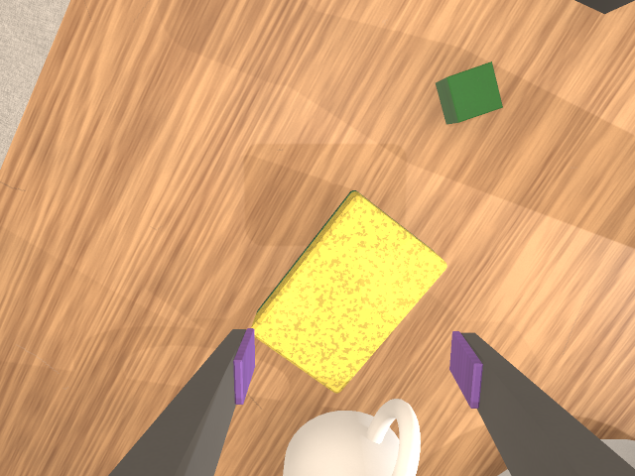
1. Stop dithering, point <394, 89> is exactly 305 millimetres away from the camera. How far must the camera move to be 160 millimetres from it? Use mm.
145 millimetres
